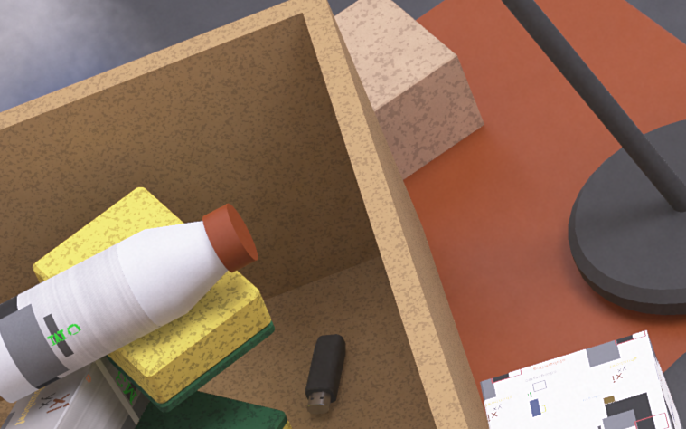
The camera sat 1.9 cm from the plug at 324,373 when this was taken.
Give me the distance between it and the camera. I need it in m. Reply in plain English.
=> That 1.9 cm doesn't fit this picture. I'd estimate 1.9 m.
